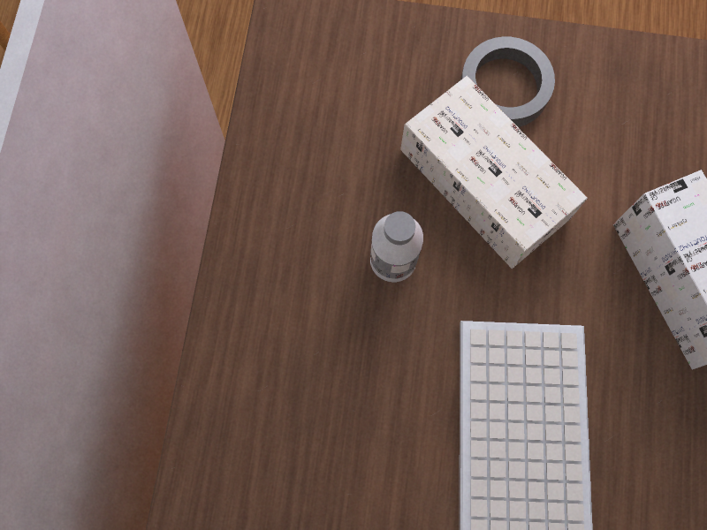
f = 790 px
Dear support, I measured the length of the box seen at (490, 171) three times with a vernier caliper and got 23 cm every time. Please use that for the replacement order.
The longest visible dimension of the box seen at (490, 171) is 23 cm.
